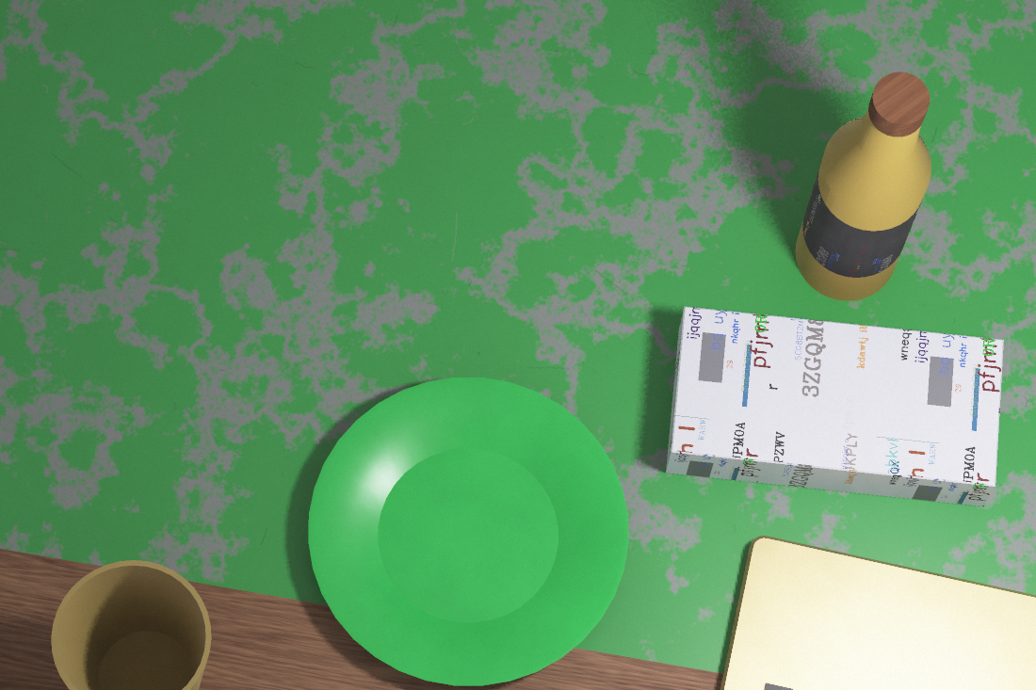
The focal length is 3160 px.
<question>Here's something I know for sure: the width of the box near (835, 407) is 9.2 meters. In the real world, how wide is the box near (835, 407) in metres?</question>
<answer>9.2 meters can't be right. It looks like about 0.1 meters.</answer>
